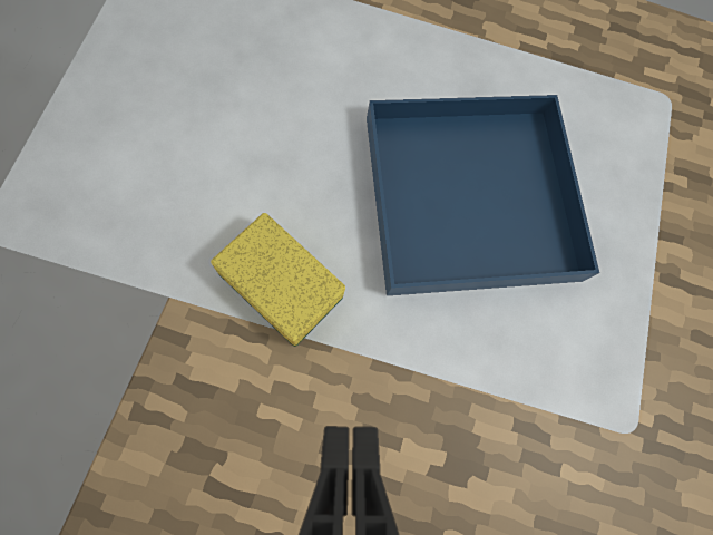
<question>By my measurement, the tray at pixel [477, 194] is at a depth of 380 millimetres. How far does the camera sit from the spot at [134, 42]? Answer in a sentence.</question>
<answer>The distance from the camera to the spot at [134, 42] is 396 millimetres.</answer>
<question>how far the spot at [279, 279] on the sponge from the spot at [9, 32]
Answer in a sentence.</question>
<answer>The spot at [279, 279] on the sponge and the spot at [9, 32] are 1154 millimetres apart.</answer>
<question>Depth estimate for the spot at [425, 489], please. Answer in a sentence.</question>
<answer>The depth at the spot at [425, 489] is 320 millimetres.</answer>
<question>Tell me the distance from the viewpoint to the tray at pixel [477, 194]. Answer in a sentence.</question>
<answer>Seen from the camera, the tray at pixel [477, 194] lies at a depth of 380 millimetres.</answer>
